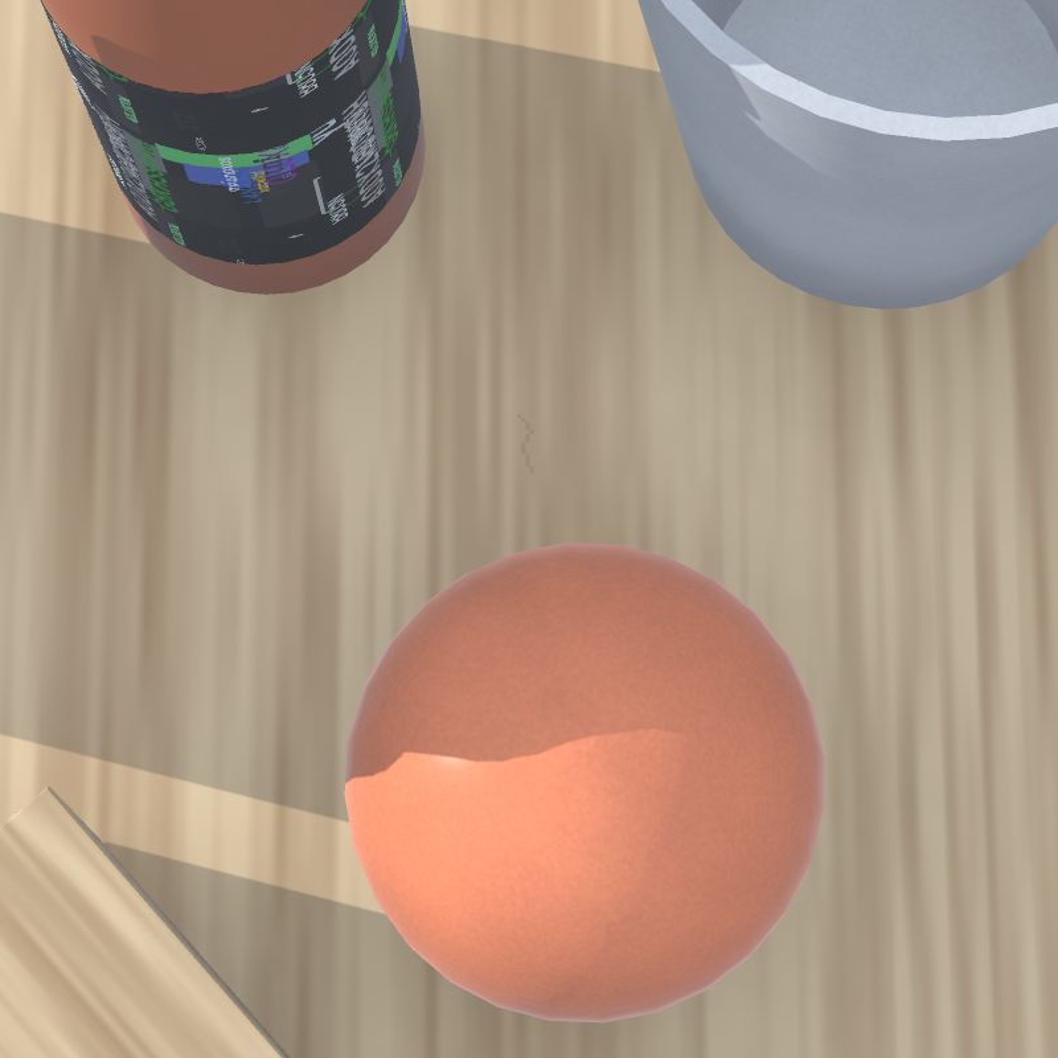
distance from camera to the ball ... 45.5 cm
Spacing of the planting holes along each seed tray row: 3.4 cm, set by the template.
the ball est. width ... 6.5 cm
